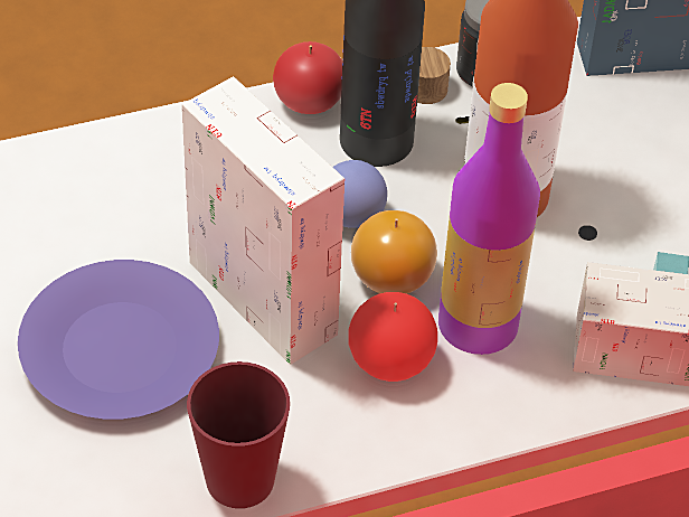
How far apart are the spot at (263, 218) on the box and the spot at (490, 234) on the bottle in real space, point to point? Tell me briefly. Around 0.6 ft, point to point.
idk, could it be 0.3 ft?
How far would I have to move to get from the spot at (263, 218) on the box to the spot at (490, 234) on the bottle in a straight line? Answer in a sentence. My estimate is 0.6 ft.
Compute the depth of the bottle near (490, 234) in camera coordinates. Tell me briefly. Approximately 5.3 ft.
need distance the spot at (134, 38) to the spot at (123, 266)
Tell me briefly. Straight line: 4.8 ft.
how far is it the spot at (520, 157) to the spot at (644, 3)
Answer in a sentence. They're about 1.3 ft apart.
